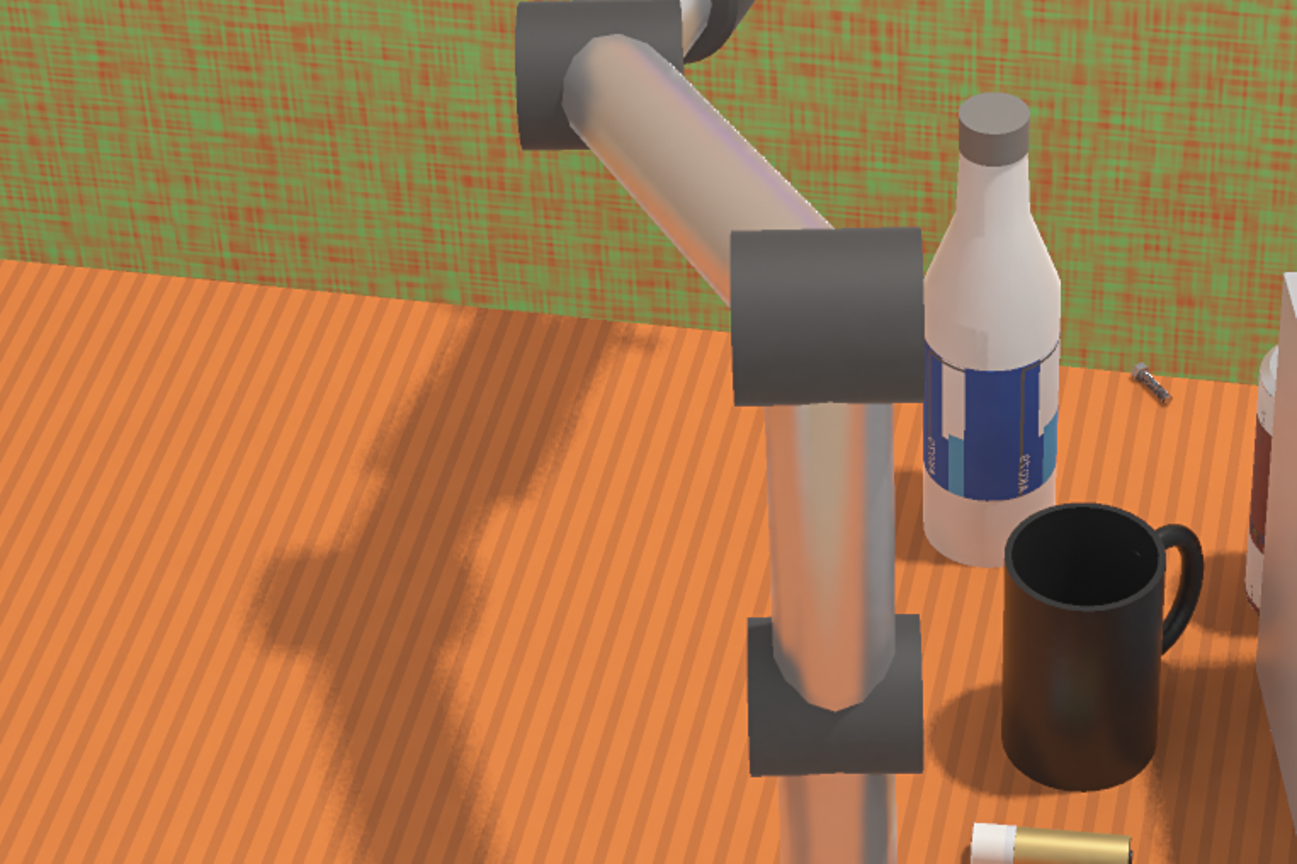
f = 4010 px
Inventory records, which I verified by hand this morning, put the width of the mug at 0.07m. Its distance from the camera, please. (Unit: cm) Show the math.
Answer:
Actual span = 7.0 cm, as given
Edge pixels: (1004, 643), (1167, 651)
Span in pixels = √((1167 − 1004)² + (651 − 643)²) = 163 px
Depth = focal length × actual span / span in pixels = 4010 × 7.0 / 163 = 172.2 cm
